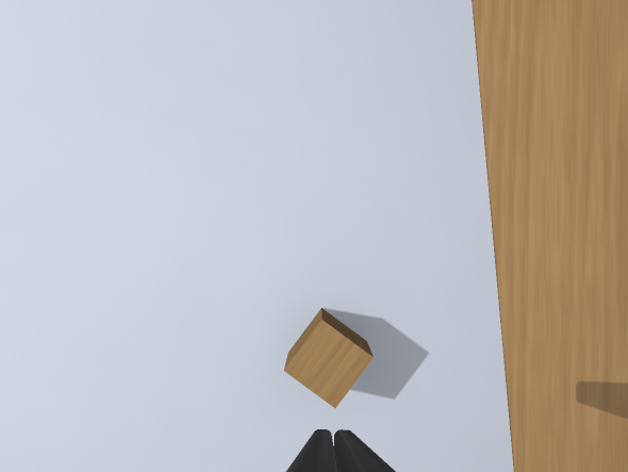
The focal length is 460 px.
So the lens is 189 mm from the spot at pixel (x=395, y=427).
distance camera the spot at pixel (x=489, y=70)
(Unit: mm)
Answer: 186
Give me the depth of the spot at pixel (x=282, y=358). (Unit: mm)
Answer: 189
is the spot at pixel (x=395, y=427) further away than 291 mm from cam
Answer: No
